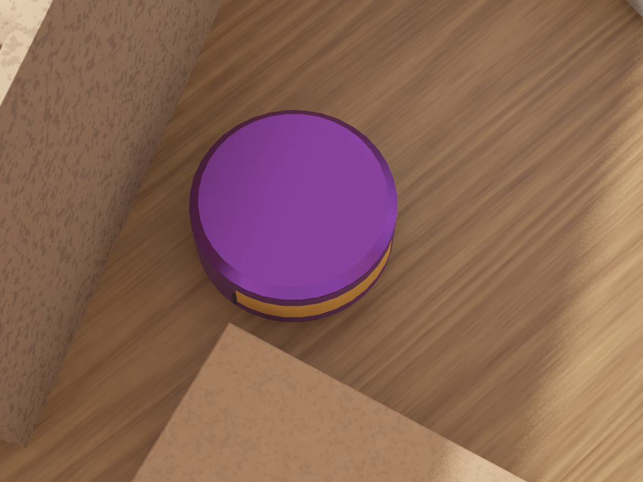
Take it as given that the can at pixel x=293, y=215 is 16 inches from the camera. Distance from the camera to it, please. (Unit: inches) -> From what you told me, 16 inches.
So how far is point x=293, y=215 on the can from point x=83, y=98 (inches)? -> 3.3 inches
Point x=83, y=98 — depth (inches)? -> The camera is 14 inches from point x=83, y=98.
